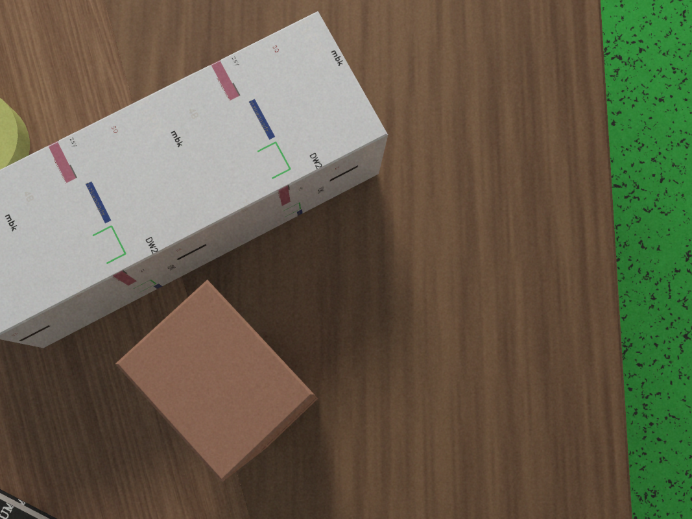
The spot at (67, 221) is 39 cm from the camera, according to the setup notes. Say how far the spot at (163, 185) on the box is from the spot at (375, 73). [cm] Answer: 14.9 cm.
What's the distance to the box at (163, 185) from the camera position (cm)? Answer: 39.4 cm.
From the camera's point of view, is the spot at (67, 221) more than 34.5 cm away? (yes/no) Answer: Yes.
